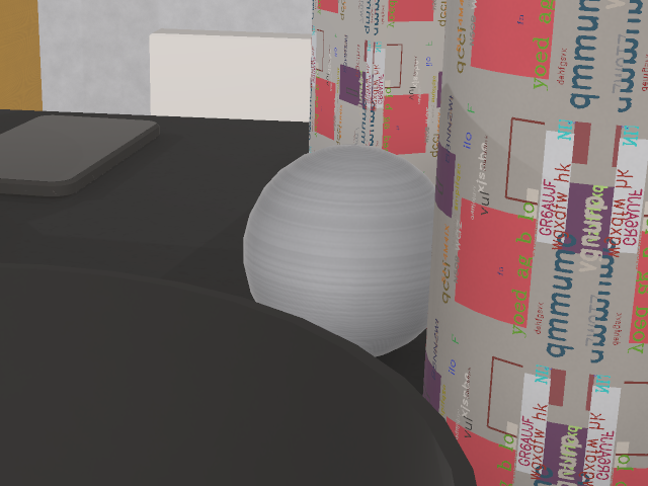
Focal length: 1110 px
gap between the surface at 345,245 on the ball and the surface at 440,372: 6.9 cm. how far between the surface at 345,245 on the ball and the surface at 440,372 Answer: 6.9 cm
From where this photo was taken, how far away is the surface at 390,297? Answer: About 36.5 cm
